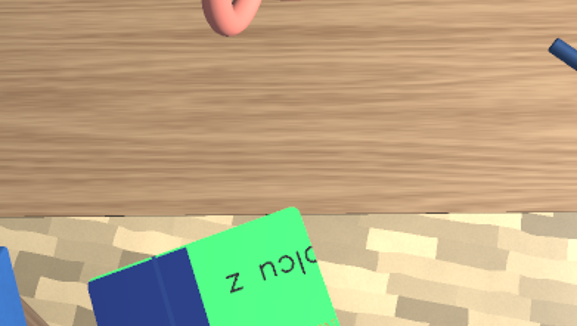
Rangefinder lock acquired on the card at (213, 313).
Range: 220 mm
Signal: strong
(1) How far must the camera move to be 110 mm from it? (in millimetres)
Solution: 110 mm
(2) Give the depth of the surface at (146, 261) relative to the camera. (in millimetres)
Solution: 225 mm
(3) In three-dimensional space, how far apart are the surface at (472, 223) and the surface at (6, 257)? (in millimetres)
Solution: 171 mm
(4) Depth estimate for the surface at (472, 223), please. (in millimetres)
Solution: 223 mm
